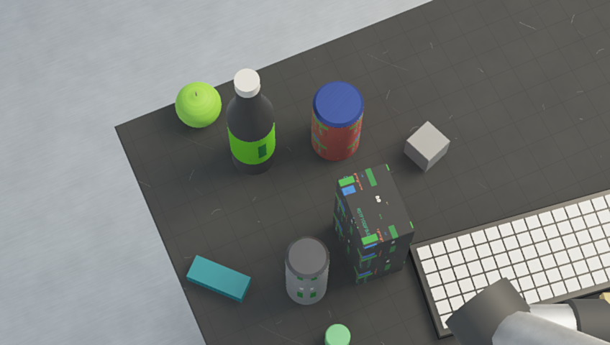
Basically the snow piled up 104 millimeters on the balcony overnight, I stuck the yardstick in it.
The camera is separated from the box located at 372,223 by 1261 millimeters.
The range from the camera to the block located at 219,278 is 1386 millimeters.
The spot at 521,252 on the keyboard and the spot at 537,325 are 372 millimeters apart.
